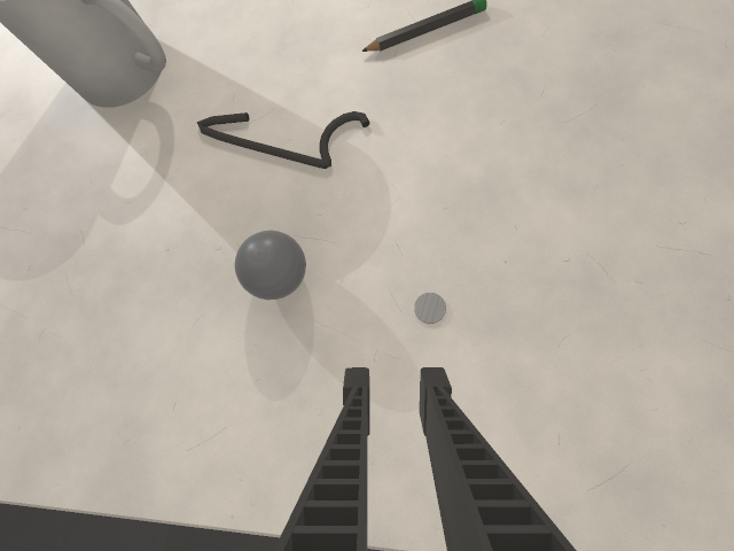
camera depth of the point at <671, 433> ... 23 centimetres.
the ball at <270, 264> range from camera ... 24 centimetres.
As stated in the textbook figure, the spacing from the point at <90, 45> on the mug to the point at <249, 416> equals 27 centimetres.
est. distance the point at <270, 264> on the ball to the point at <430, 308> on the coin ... 10 centimetres.
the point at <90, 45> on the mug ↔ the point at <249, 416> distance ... 27 centimetres.
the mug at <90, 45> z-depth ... 29 centimetres.
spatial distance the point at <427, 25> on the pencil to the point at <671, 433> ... 31 centimetres.
